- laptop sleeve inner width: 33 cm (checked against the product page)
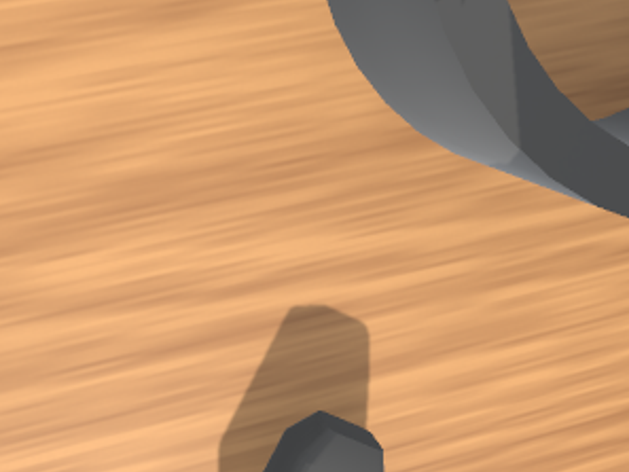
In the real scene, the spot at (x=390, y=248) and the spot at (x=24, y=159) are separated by 6.5 cm, point to point.
